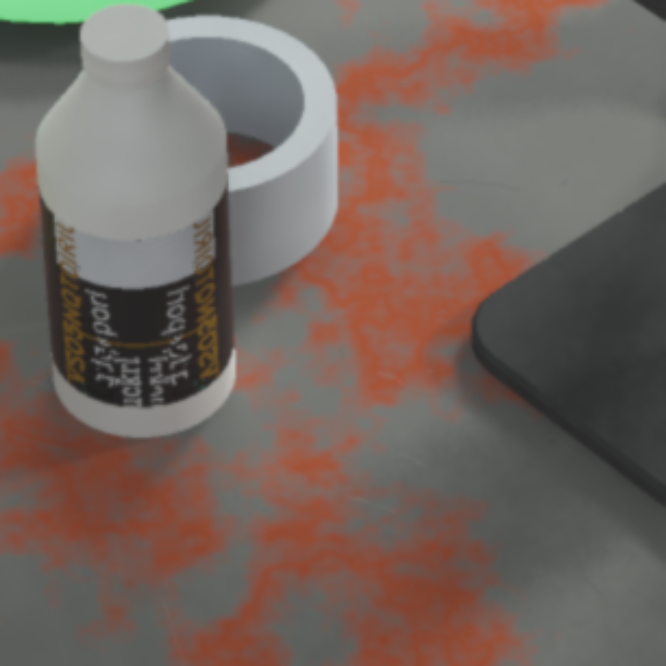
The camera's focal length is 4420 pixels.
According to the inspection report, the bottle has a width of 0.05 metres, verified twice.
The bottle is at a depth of 1.18 metres.
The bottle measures 0.05 metres across.
